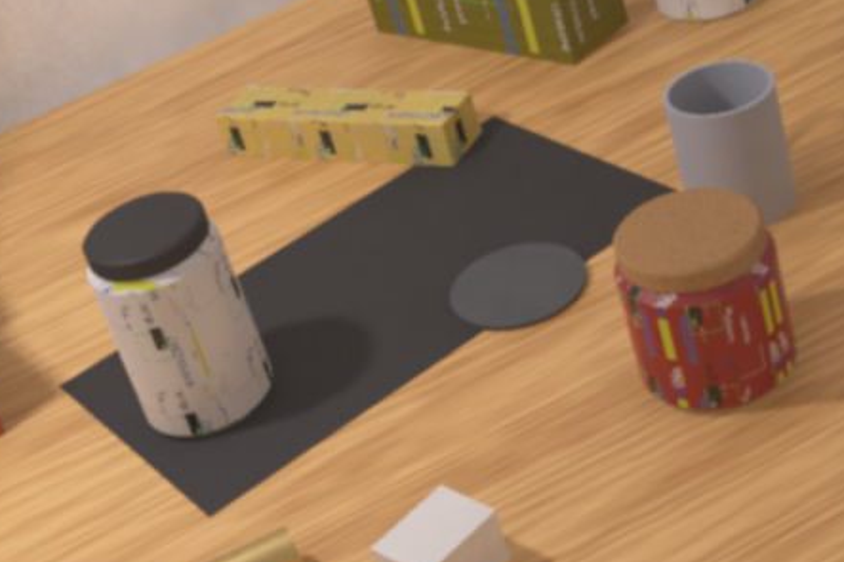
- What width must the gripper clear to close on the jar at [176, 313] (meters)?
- Approx. 0.078 metres.
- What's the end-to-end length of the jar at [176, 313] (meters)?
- Approx. 0.145 metres.
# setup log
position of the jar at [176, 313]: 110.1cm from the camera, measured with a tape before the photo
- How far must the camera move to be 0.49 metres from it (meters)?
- 0.611 metres.
